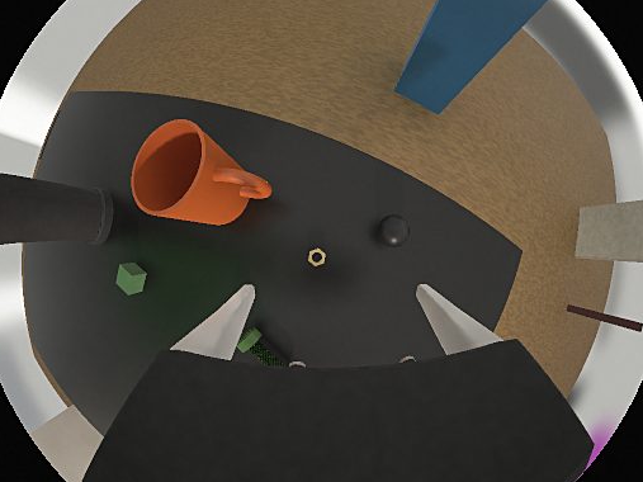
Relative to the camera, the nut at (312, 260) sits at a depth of 218 mm.
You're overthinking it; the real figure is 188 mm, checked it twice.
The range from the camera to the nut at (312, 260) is 188 mm.
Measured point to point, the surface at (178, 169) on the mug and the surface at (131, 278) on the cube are 130 mm apart.
